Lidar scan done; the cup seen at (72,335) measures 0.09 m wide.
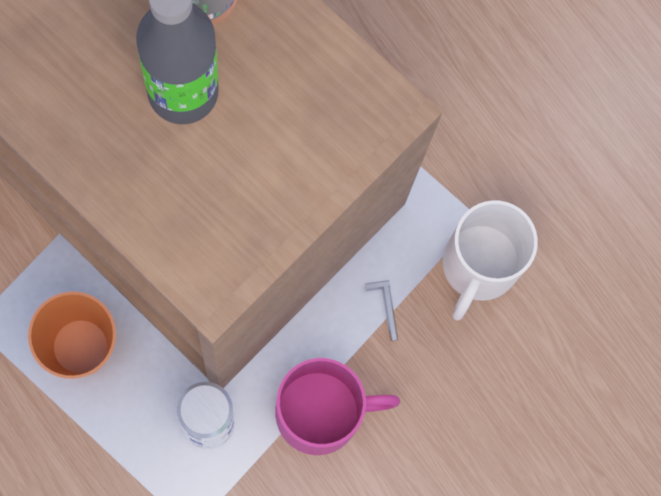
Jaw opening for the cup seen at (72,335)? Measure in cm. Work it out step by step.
Physical size ≈ 9.0 cm (your figure)
There's nothing to calculate: the width is 9.0 cm.
